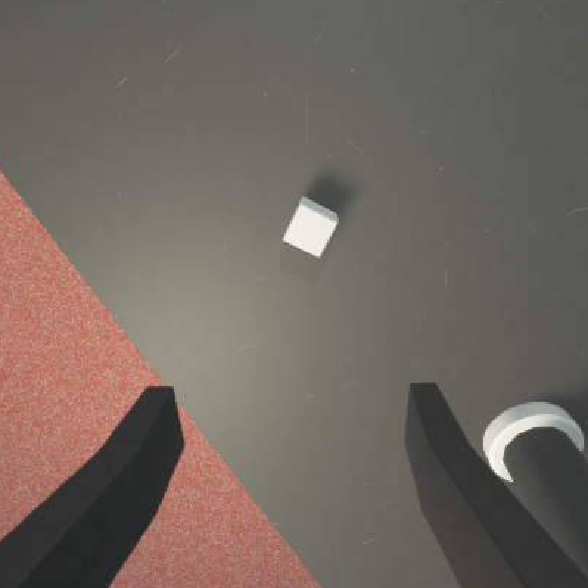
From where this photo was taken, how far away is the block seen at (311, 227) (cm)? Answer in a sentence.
Its depth is about 29 centimeters.
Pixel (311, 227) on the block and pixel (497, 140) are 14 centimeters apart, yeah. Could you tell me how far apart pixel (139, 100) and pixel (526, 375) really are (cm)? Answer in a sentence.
I get 37 centimeters.
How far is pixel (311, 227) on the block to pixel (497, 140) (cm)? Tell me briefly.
Straight line: 14 centimeters.
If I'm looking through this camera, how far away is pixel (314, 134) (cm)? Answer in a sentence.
That's 27 centimeters.
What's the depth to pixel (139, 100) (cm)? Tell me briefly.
28 centimeters.
